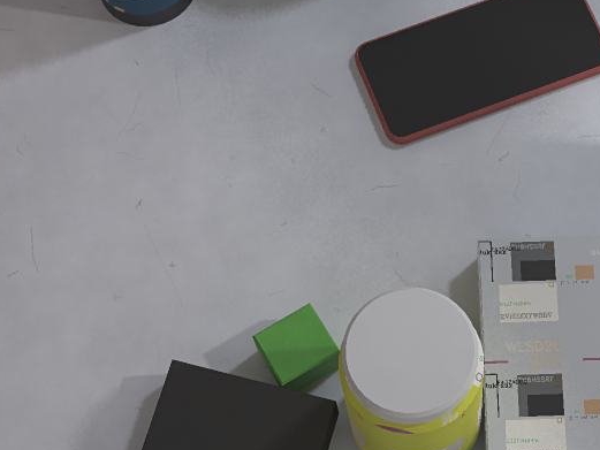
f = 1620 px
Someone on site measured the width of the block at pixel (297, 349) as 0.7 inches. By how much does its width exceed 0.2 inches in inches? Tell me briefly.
Going by the figure you gave, it's 0.5 inches.

